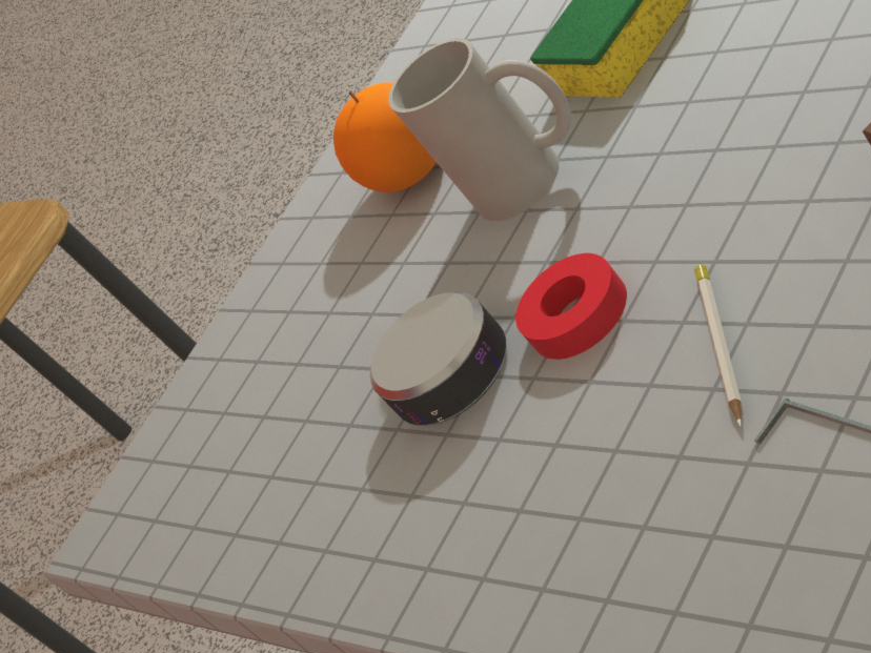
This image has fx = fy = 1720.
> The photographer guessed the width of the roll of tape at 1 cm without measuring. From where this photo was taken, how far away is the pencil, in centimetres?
95 cm or so.
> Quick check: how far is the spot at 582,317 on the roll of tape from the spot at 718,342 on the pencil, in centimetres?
About 10 cm, straight-line.
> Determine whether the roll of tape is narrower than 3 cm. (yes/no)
no
